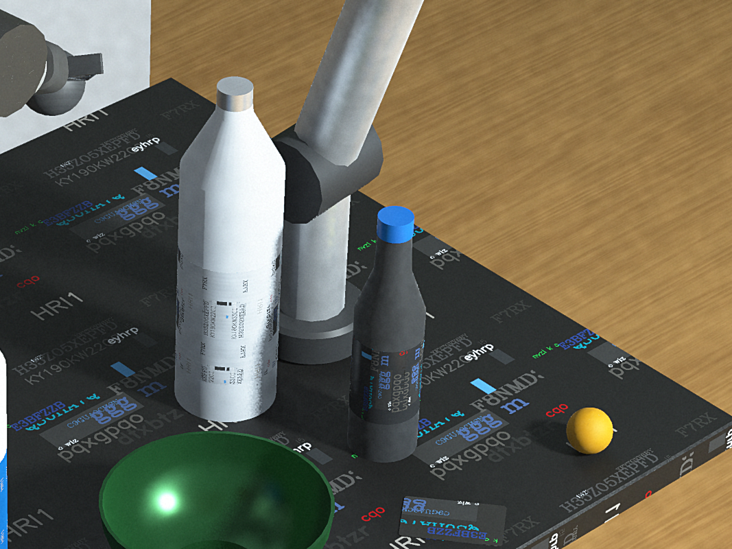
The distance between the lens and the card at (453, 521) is 10.1 ft.
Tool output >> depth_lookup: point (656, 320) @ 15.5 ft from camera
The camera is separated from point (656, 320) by 15.5 ft.
